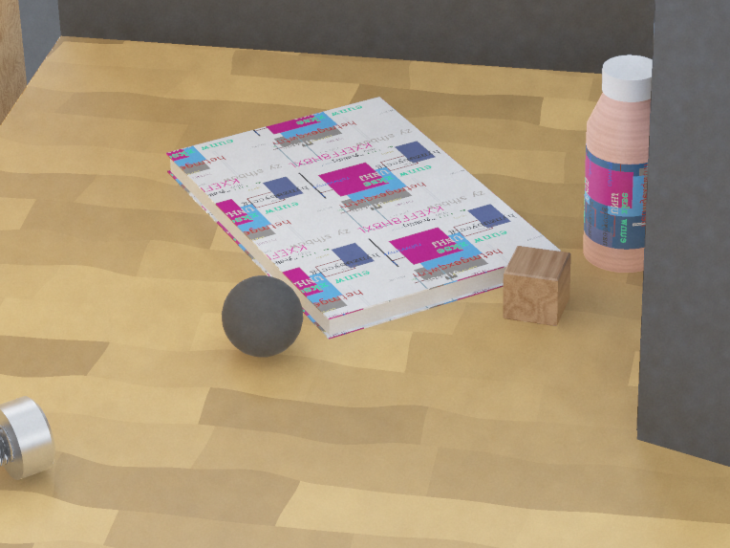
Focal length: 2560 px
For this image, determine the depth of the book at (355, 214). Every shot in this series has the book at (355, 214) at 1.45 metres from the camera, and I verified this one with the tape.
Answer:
The answer is 1.45 metres.
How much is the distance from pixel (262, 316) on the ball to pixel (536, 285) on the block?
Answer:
It comes to 0.15 metres.
